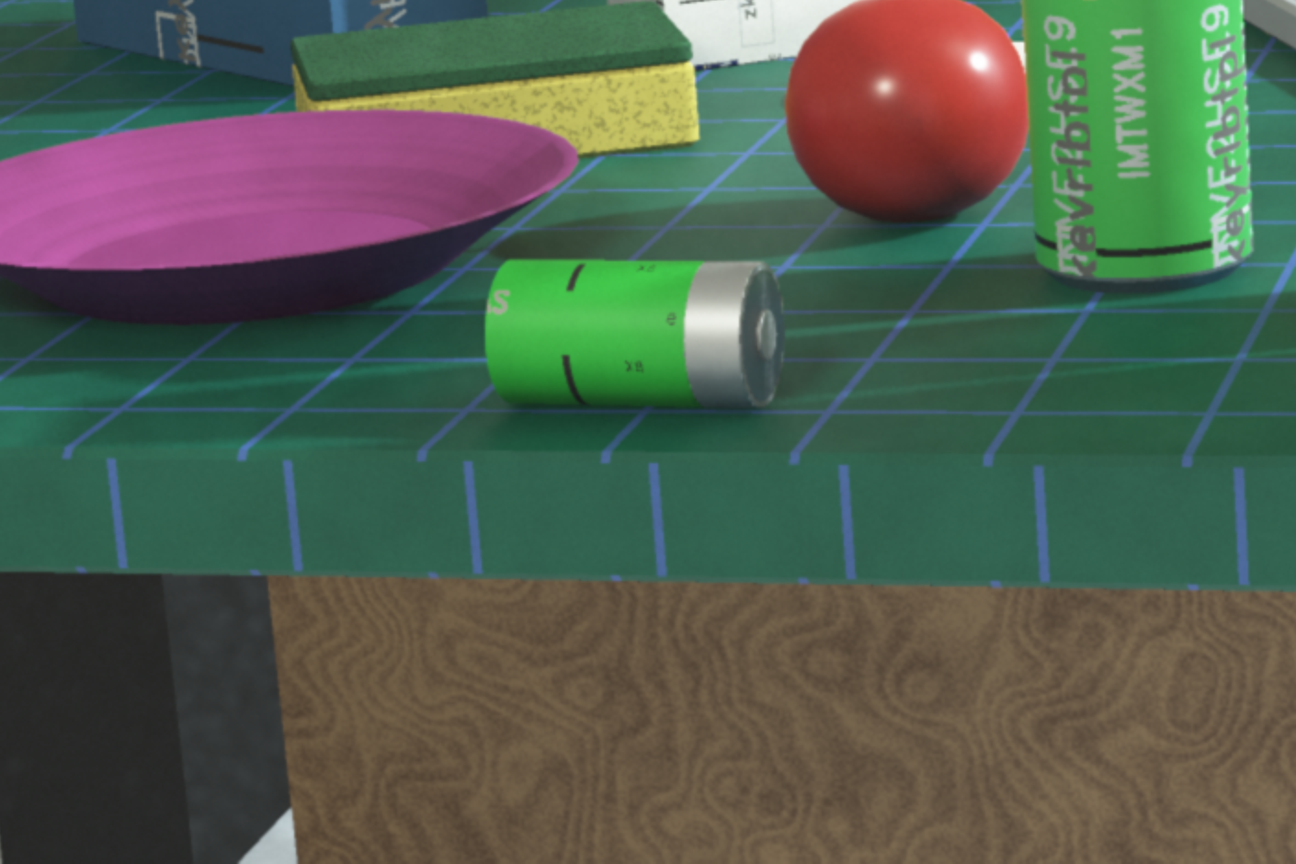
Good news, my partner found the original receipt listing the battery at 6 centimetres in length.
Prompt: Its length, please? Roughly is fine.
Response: 6 centimetres

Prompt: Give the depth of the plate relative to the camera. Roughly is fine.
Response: 107 centimetres

